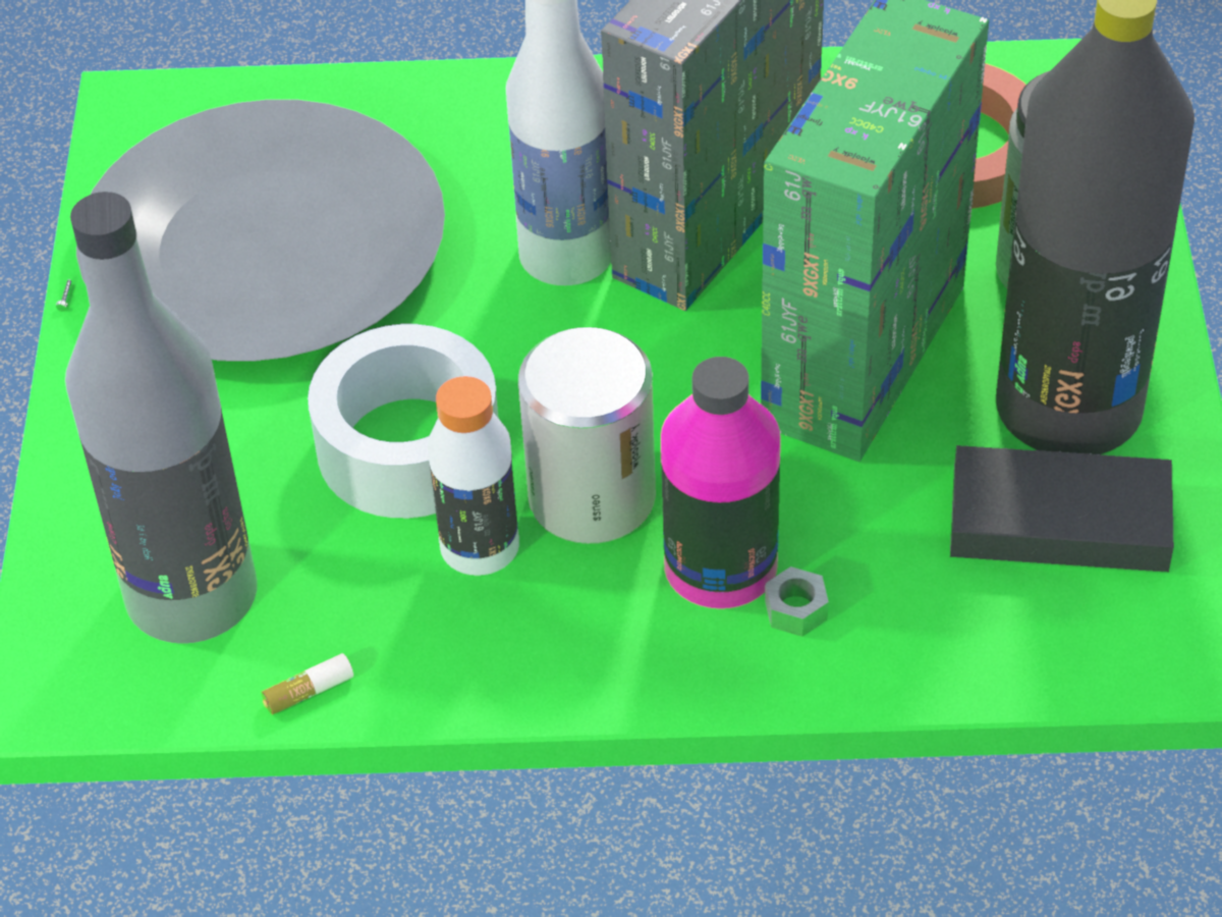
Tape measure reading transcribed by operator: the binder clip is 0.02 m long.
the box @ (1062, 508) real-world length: 0.12 m
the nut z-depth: 1.57 m
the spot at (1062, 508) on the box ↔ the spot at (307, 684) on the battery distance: 0.44 m
